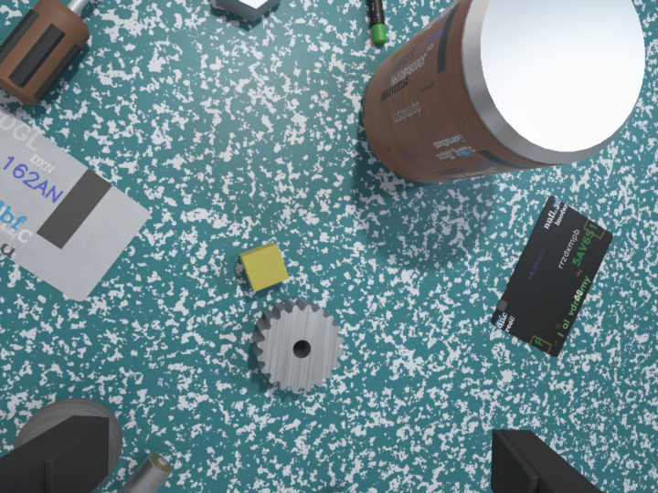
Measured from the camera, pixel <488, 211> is 28.6 cm away.
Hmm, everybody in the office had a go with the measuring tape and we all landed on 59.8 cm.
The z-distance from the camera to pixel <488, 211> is 59.8 cm.
